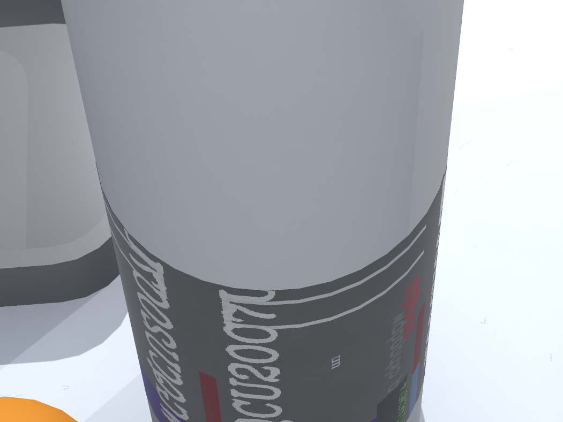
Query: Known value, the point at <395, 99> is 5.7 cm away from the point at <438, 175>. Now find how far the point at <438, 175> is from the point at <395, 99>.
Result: 5.7 cm
